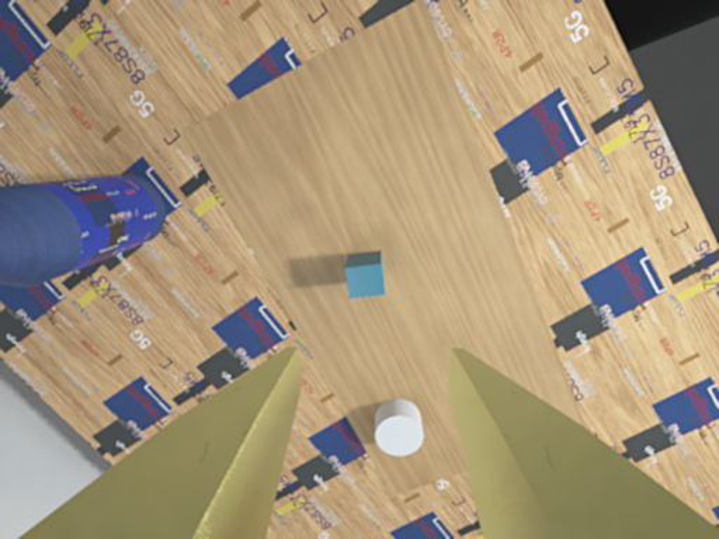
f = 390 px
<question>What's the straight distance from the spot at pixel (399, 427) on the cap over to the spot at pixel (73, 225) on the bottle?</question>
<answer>Measured in 3D, the distance from the spot at pixel (399, 427) on the cap to the spot at pixel (73, 225) on the bottle is 0.332 m.</answer>
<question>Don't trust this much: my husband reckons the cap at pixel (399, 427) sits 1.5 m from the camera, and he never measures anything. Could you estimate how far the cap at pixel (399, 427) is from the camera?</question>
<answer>The camera sees the cap at pixel (399, 427) at a depth of 0.399 m.</answer>
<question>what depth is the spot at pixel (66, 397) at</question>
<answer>The spot at pixel (66, 397) is at a depth of 0.443 m.</answer>
